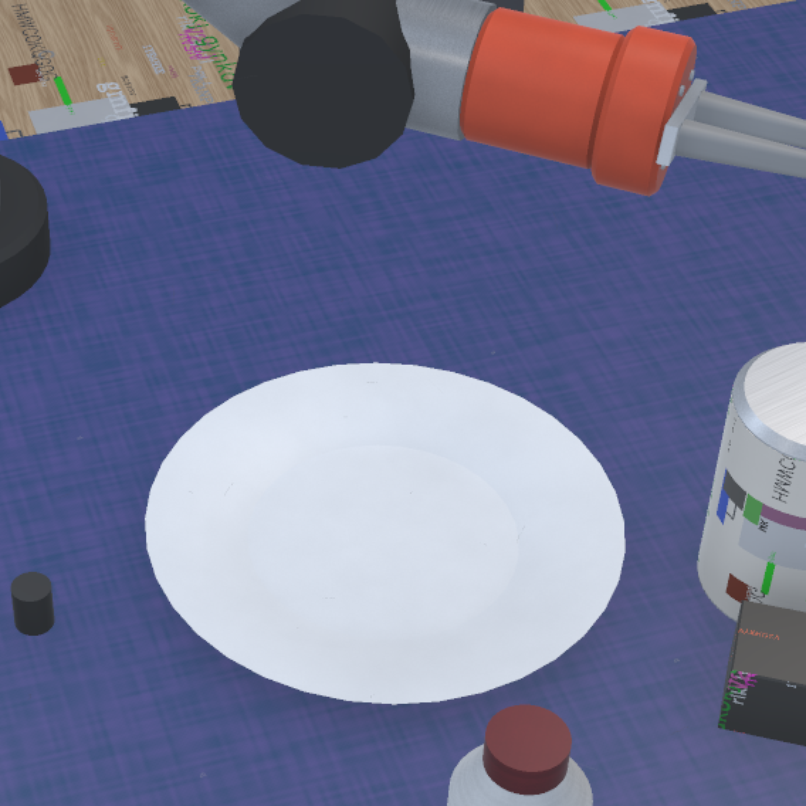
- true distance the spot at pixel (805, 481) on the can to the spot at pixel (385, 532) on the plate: 8 inches
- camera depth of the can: 34 inches
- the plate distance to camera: 38 inches
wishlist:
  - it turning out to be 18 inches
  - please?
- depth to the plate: 38 inches
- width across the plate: 8 inches
